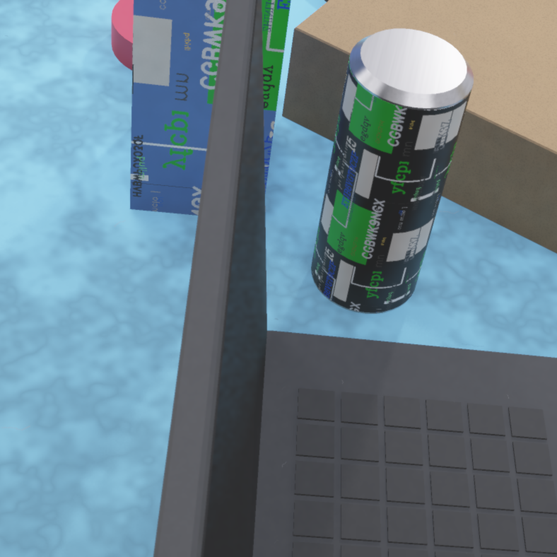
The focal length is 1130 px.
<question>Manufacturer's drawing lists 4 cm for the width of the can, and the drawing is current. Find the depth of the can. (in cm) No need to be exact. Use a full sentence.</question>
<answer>Along the camera's viewing axis, the can is 37 cm out.</answer>
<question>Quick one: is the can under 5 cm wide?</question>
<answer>Yes.</answer>
